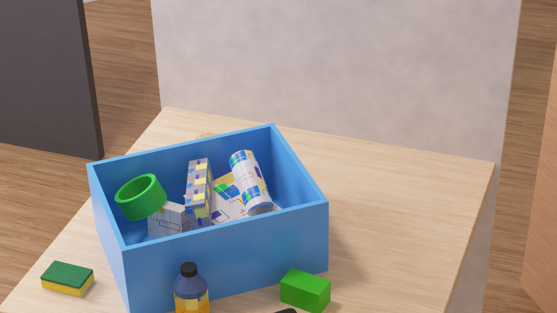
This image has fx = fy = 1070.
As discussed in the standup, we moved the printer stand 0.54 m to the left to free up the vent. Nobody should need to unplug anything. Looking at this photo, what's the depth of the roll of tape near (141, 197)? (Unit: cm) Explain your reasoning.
Physical span ≈ 9.2 cm
Endpoints: (121, 210), (160, 185)
Span in pixels = sqrt((160 - 121)^2 + (210 - 185)^2) = 46 px
Distance = focal length * physical span / span in pixels = 1070 * 9.2 / 46 = 214.0 cm
